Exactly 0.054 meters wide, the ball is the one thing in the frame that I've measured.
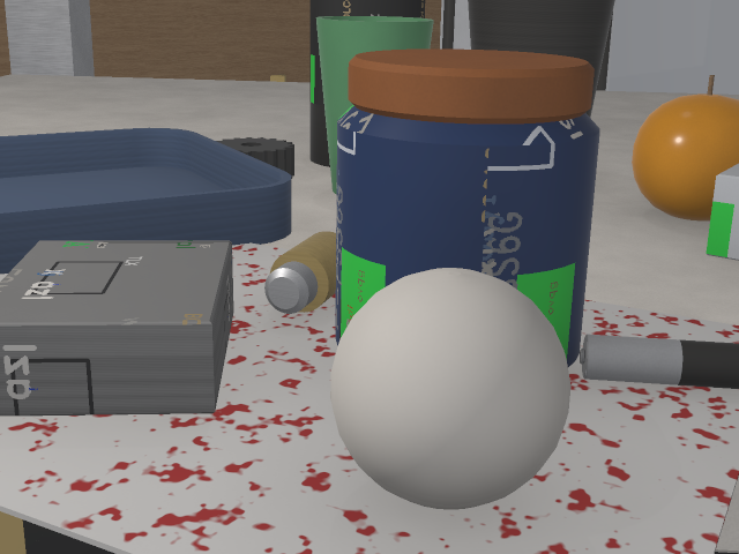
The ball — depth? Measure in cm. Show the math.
Physical size = 5.4 cm (given)
Edges: (336, 350), (564, 426)
Apparent size = √((564 - 336)² + (426 - 350)²) = 240 px
Focal length ≈ 960 px
Depth = focal length · physical size / apparent size = 960 · 5.4 / 240 = 21.6 cm
